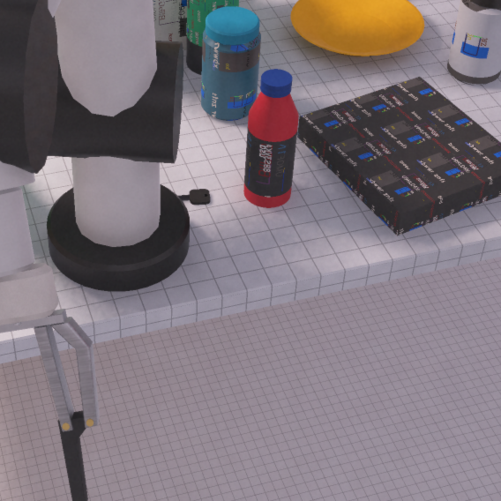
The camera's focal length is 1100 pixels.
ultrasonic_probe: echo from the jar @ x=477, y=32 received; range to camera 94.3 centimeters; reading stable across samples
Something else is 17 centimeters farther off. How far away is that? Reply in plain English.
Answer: It works out to 111.3 centimeters.
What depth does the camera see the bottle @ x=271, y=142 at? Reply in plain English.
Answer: Depth: 82 centimeters.
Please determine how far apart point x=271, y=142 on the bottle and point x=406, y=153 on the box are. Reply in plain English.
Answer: I get 12.6 centimeters.
